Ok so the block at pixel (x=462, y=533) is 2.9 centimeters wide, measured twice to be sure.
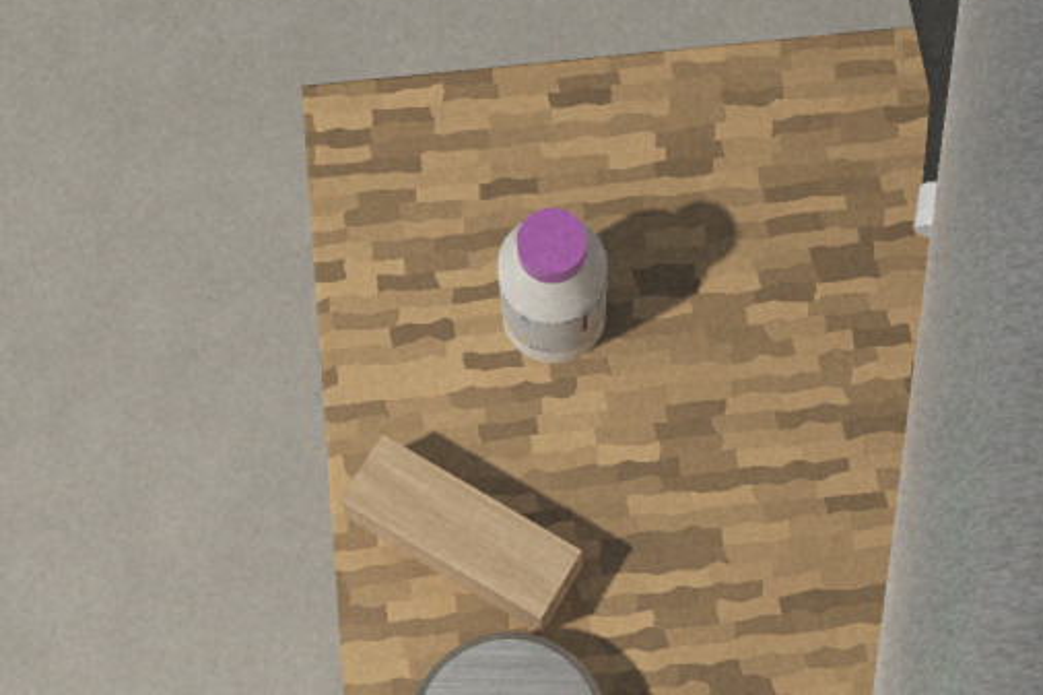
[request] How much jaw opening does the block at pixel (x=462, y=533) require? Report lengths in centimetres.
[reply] 2.9 cm
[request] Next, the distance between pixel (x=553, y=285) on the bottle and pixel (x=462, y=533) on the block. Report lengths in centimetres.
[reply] 8.4 cm
